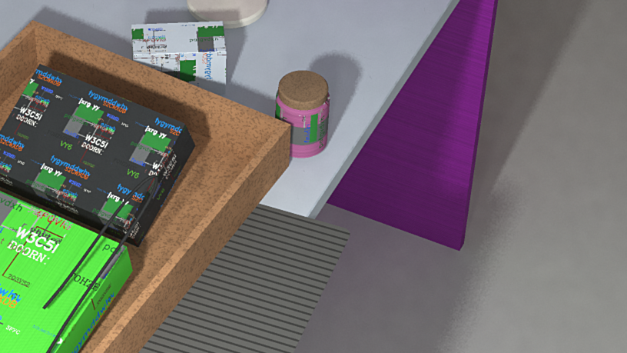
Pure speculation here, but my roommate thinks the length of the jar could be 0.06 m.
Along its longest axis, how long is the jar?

It's 0.12 m long.

